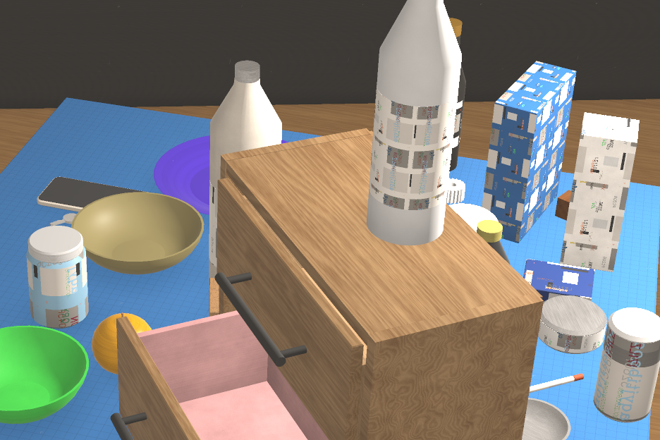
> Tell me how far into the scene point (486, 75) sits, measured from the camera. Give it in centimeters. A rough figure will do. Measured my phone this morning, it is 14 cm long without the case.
433 cm
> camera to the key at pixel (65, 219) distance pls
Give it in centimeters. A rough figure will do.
197 cm
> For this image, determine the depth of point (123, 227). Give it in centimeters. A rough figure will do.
194 cm
